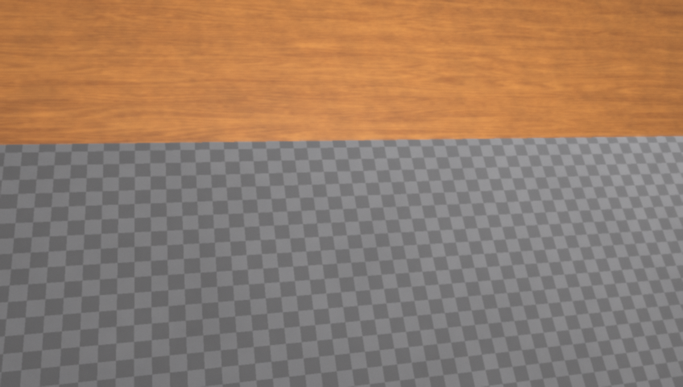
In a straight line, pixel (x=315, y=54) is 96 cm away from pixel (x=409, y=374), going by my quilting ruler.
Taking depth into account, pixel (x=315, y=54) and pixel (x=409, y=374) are 96 cm apart.
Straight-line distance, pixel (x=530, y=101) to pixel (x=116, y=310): 112 cm.
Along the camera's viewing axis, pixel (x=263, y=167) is 31 cm out.
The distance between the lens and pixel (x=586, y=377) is 30 cm.
